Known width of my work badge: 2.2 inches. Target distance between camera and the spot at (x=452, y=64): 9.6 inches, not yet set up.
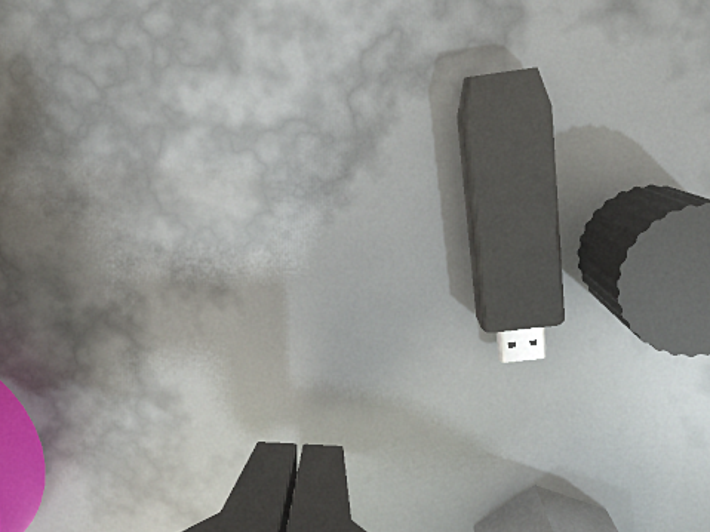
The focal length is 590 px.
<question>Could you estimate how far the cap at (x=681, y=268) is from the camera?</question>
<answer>about 3.3 inches</answer>
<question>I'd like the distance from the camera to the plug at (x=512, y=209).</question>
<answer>about 3.7 inches</answer>
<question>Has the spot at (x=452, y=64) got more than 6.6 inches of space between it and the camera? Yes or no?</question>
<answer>no</answer>
